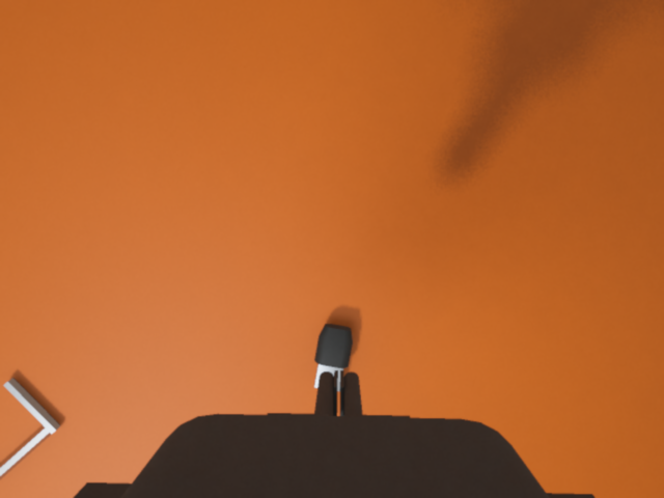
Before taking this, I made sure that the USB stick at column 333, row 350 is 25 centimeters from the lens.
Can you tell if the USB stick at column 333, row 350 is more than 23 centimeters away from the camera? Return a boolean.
True
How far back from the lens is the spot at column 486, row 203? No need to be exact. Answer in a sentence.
The depth is 26 centimeters.
